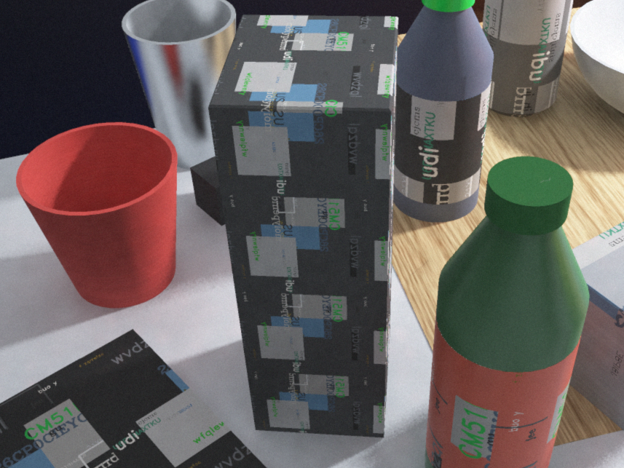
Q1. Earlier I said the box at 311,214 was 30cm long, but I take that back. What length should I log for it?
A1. About 20.5cm

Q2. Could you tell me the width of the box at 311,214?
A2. About 6.8cm

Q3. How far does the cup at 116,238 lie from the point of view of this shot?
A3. About 46.2cm

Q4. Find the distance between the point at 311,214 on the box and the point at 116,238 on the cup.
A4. About 16.6cm

